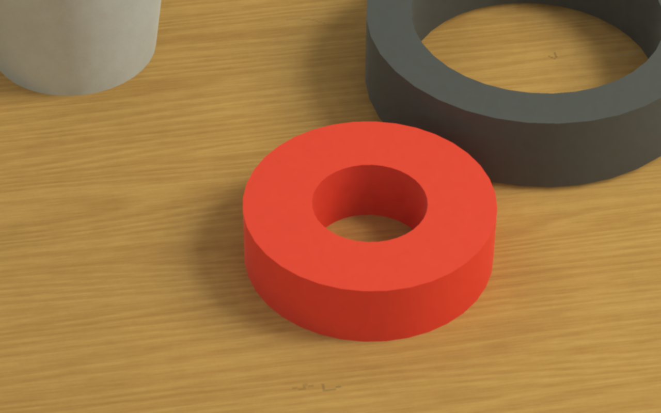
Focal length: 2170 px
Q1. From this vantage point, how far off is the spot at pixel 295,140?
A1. roughly 617 millimeters

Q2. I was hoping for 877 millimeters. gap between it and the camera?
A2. roughly 617 millimeters

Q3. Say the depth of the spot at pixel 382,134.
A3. roughly 619 millimeters

